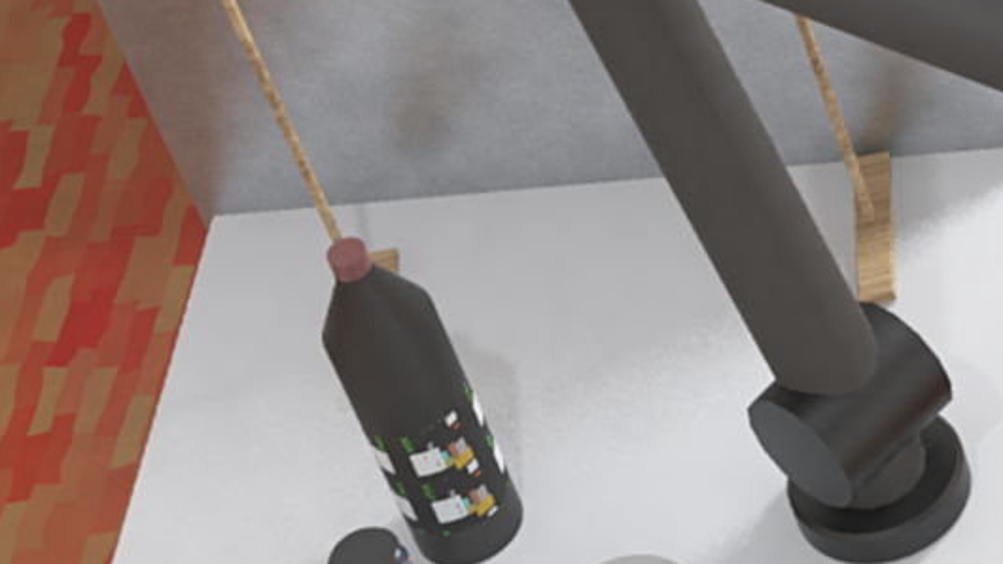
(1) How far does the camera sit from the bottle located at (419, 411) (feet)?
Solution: 11.8
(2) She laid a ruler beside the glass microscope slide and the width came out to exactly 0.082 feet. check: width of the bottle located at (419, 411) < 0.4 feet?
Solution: yes
